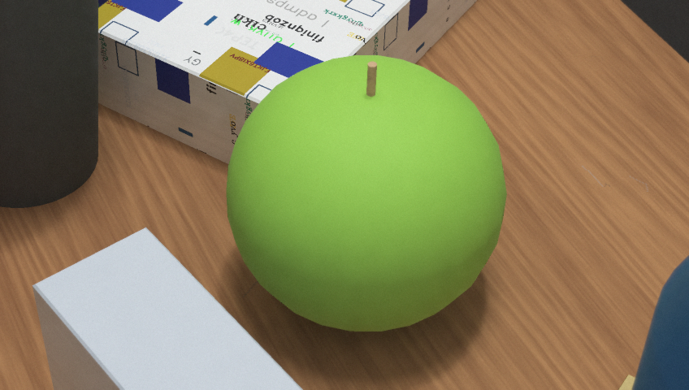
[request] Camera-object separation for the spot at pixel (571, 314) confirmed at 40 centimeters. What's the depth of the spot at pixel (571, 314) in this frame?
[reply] 40 centimeters
